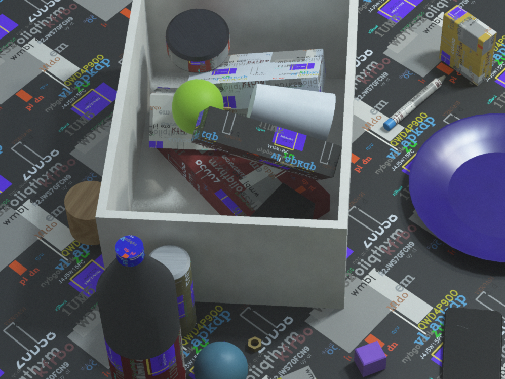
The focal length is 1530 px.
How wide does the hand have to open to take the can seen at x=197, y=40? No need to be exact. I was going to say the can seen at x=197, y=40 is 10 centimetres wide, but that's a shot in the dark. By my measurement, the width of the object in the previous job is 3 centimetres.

~8 centimetres

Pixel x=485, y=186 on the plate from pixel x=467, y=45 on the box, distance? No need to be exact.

~21 centimetres

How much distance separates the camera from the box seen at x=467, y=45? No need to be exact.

~212 centimetres

